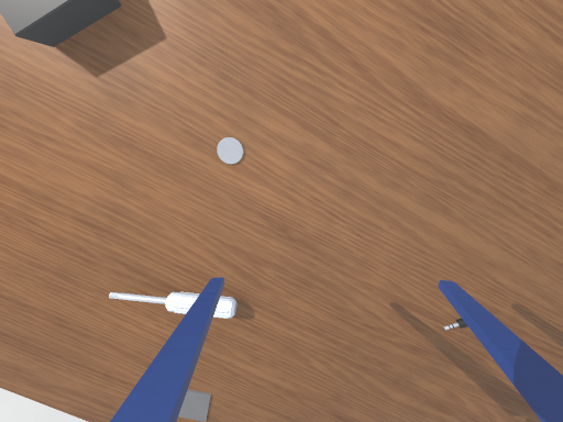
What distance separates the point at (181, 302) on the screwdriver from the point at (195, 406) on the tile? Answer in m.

0.173

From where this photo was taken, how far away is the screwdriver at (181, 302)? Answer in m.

0.255

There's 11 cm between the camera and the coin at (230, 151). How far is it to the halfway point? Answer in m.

0.055

